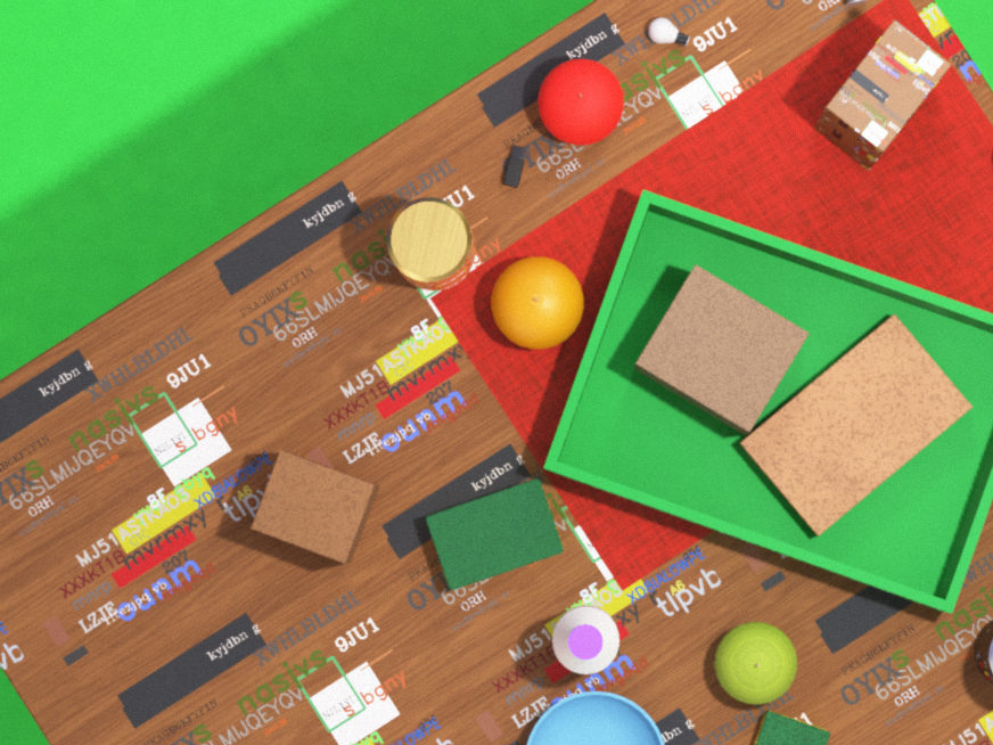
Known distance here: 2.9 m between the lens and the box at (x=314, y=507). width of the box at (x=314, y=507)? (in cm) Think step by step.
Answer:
Depth ≈ 290.0 cm, as given
Endpoints: (265, 488), (363, 525)
Span in pixels = √((363 − 265)² + (525 − 488)²) = 105 px
Focal length ≈ 3340 px
Real span = depth × span in pixels ÷ focal length = 290.0 × 105 ÷ 3340 = 9.1 cm
